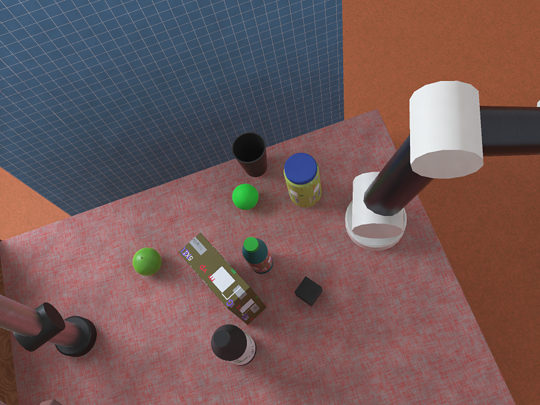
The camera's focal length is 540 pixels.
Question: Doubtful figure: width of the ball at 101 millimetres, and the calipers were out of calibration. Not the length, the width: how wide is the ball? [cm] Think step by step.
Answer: Depth ≈ 126.0 cm
Endpoints: (236, 187), (254, 206)
Size in pixels = √((254 - 236)² + (206 - 187)²) = 26 px
True size = depth · size in pixels / focal length = 126.0 · 26 / 540 = 6.1 cm
